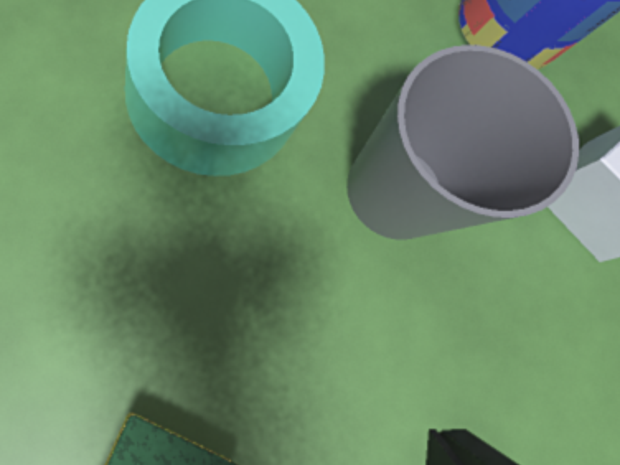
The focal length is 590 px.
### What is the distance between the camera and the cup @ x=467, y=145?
368 mm

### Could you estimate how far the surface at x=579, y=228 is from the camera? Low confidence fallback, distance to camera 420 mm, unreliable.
411 mm

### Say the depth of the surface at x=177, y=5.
321 mm

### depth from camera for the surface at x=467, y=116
354 mm

